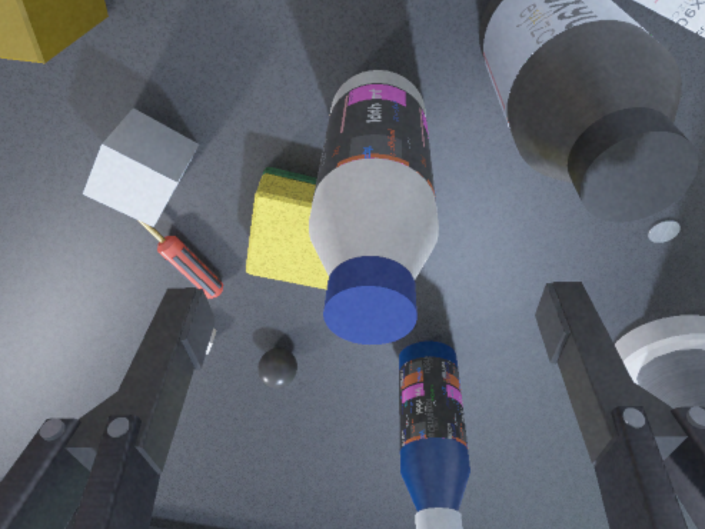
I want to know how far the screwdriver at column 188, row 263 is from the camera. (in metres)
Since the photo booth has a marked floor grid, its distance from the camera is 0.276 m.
It's 0.276 m, as stated.
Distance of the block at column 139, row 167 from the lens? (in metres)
The camera is 0.205 m from the block at column 139, row 167.
